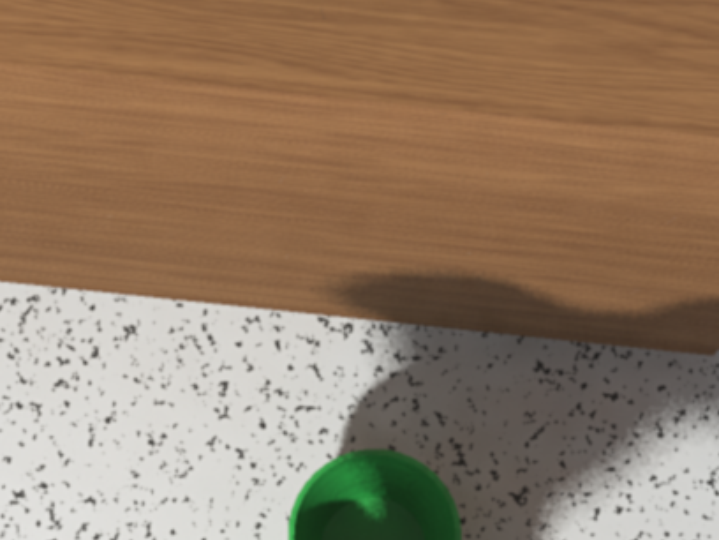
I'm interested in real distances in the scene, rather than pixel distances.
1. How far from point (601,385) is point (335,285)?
About 0.17 metres.
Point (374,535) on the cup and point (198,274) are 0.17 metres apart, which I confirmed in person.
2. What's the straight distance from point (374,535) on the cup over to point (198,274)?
0.17 metres.
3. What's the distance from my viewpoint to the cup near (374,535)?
About 1.6 metres.
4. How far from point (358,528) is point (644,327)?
About 0.18 metres.
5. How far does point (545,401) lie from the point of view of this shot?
About 1.62 metres.
